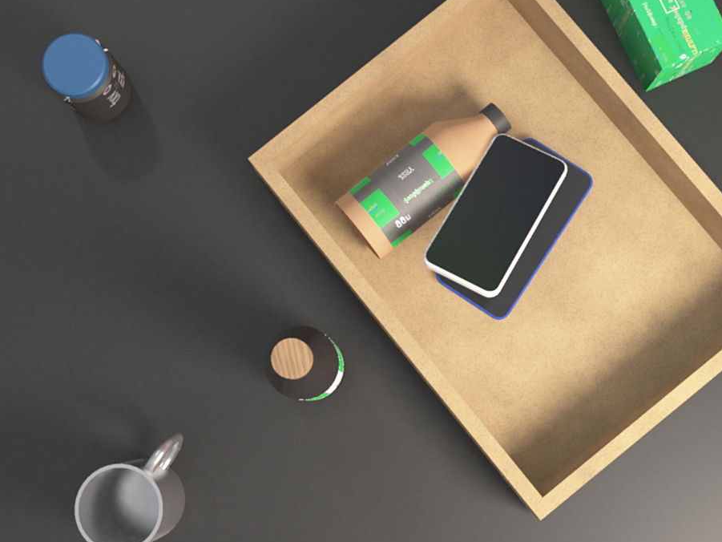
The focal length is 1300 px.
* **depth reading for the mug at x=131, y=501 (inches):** 46.5
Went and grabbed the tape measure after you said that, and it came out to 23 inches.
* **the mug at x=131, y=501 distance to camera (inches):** 23
